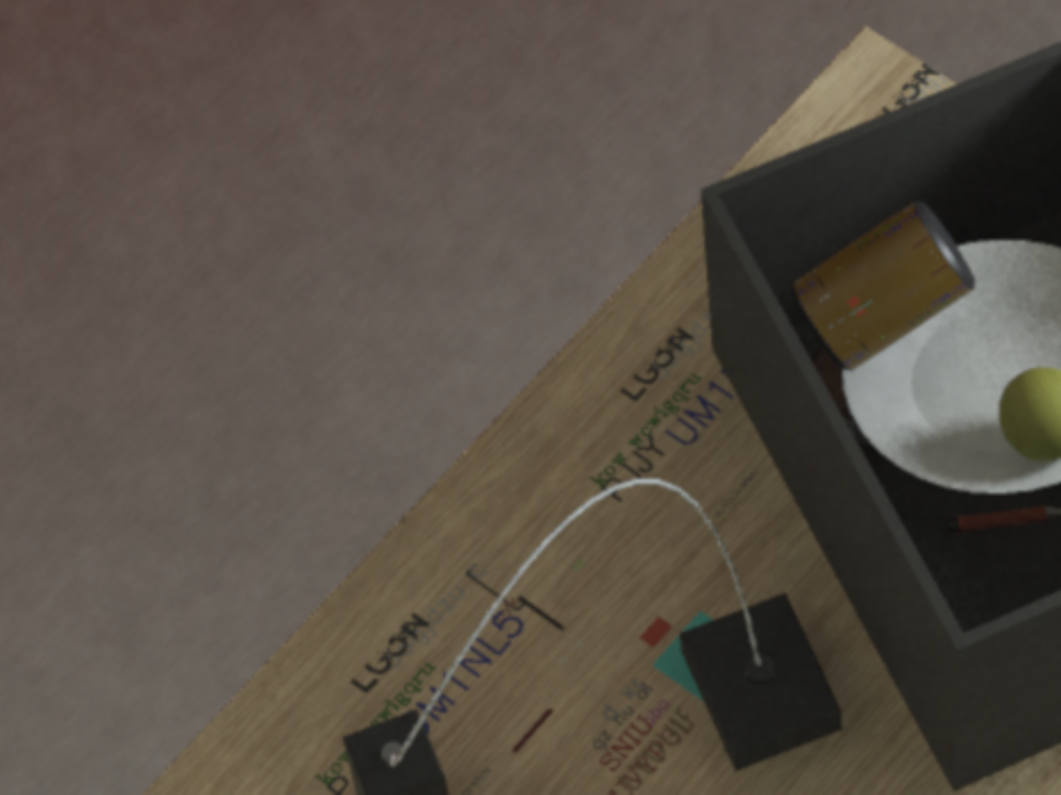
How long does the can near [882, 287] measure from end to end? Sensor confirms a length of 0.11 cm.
About 0.11 meters, going by the photo. Is 0.11 cm a typo?
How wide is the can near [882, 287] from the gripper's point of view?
approx. 0.07 meters
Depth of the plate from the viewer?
approx. 3.05 meters
